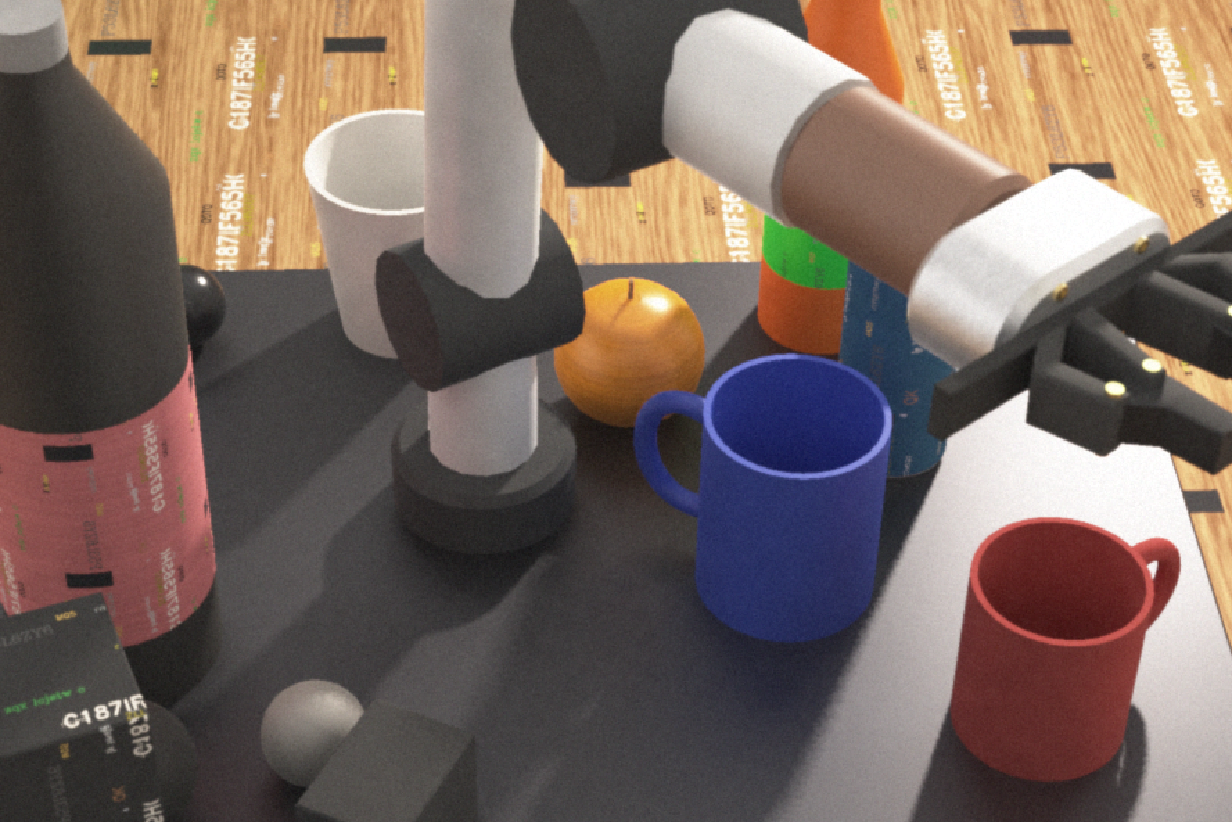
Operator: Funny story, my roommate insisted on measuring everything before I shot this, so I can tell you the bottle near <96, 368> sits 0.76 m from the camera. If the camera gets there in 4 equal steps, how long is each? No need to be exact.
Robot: 0.19 m.
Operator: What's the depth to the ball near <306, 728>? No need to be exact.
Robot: 0.81 m.
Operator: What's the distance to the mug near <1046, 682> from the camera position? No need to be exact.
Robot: 0.82 m.
